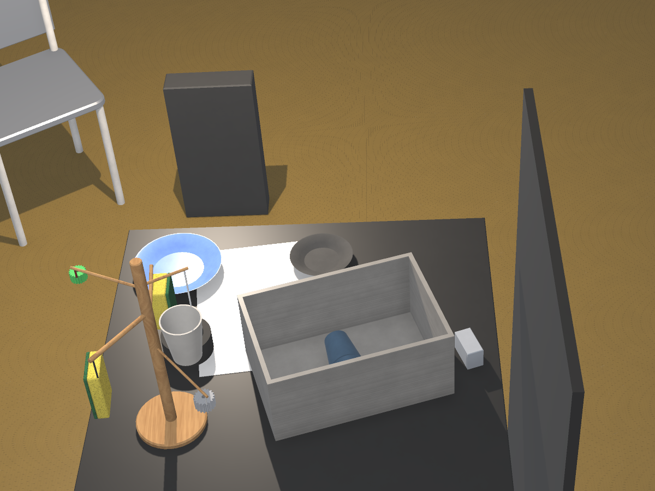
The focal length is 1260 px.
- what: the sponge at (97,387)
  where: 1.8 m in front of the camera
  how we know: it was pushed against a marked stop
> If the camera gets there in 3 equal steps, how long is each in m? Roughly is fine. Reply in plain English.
That would be 0.6 m.
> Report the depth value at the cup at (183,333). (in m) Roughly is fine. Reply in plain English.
Depth: 1.8 m.
